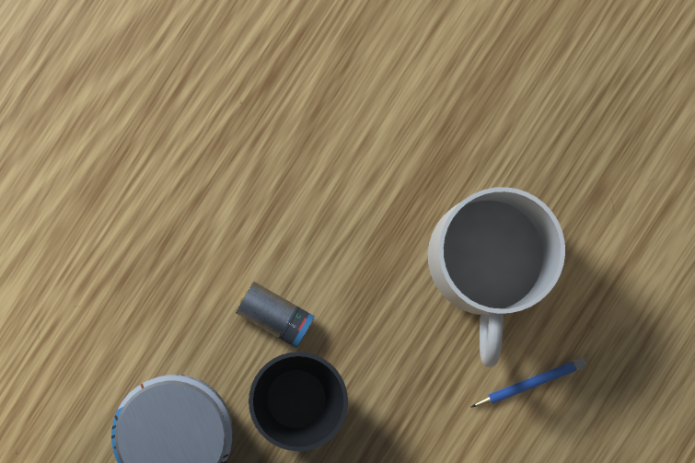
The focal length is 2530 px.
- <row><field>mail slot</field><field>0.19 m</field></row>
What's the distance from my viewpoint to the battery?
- 1.77 m or so.
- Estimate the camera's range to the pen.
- About 1.79 m from the camera.
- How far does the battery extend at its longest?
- It's 0.05 m long.
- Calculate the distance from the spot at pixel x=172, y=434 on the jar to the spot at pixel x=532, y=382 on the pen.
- Straight line: 0.27 m.
